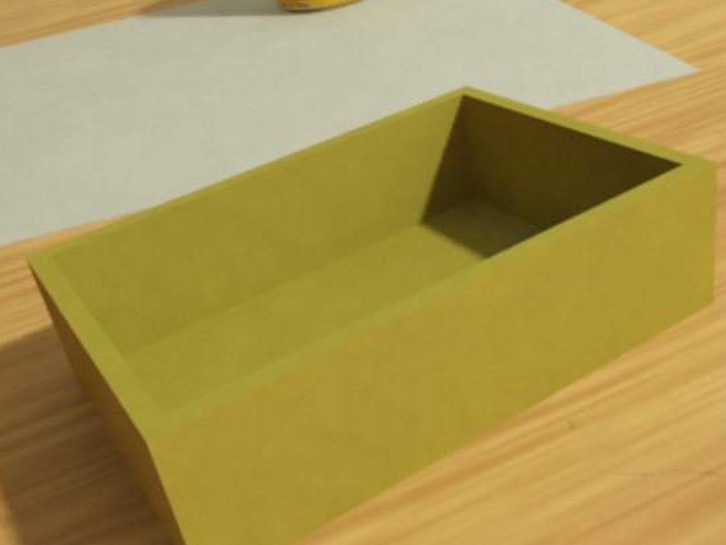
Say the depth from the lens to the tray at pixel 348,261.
It's about 296 mm away.

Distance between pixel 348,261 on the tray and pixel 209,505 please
Close to 129 mm.

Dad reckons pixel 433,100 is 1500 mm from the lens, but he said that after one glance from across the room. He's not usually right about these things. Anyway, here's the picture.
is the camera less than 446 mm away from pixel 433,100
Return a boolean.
true

